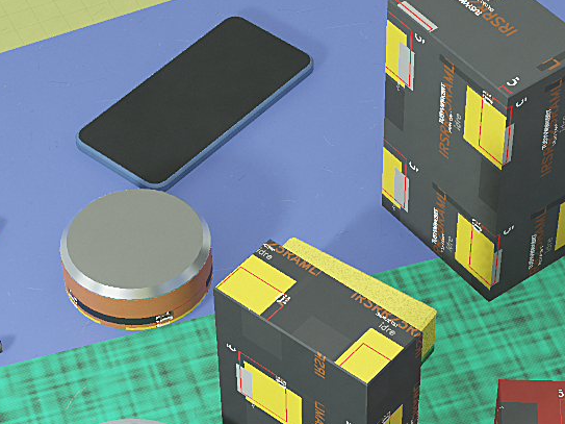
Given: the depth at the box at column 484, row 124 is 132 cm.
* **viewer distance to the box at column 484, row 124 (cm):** 132
